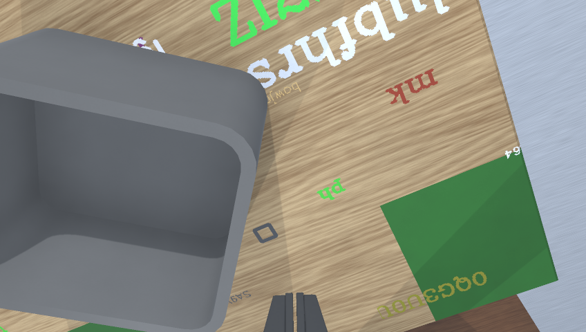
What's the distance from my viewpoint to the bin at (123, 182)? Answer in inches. 11.2 in
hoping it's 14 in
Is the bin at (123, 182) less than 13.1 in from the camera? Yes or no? yes
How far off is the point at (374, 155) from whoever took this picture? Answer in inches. 10.9 in
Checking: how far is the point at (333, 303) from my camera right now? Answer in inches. 13.3 in
